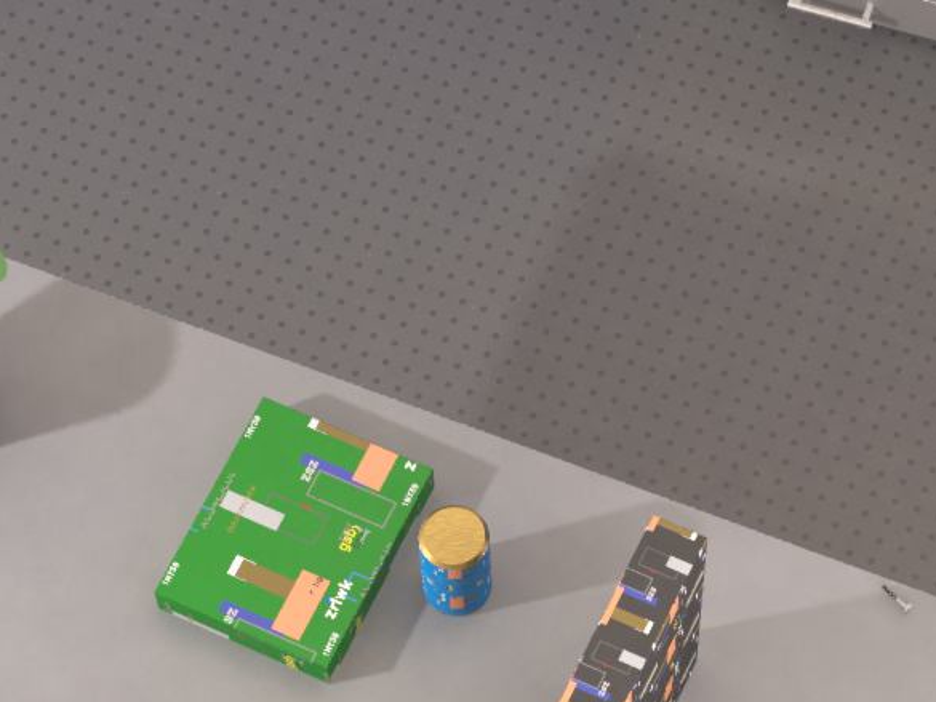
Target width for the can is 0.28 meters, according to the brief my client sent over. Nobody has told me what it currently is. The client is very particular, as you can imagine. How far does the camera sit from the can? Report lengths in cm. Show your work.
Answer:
Actual size ≈ 6.4 cm
Endpoints: (422, 562), (490, 558)
Size in pixels = √((490 - 422)² + (562 - 558)²) = 68 px
Focal length ≈ 3570 px
Distance from the camera = focal length × actual size / size in pixels = 3570 × 6.4 / 68 = 336.0 cm
